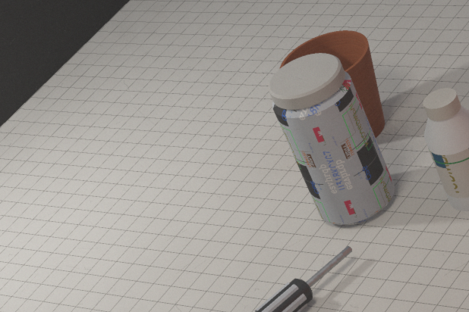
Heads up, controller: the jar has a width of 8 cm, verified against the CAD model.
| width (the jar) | 8 cm |
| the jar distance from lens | 178 cm |
